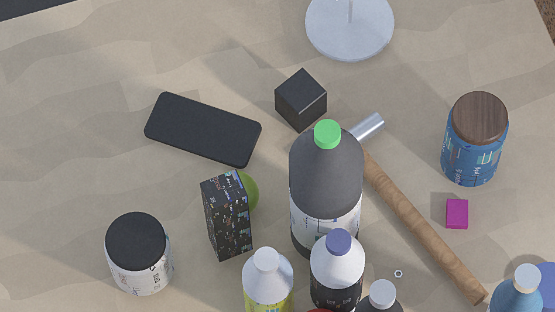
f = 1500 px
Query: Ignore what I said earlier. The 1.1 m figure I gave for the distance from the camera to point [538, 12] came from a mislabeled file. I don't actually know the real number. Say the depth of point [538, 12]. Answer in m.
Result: 2.07 m
